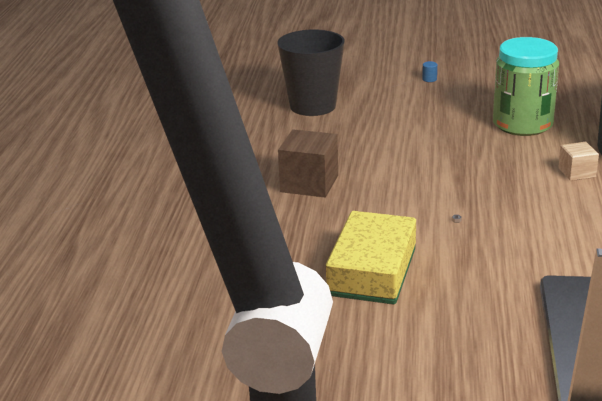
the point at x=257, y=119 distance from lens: 1402 mm
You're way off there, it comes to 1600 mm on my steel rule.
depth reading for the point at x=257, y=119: 1600 mm
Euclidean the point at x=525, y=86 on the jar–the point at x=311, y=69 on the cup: 316 mm
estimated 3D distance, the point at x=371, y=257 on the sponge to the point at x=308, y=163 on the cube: 234 mm
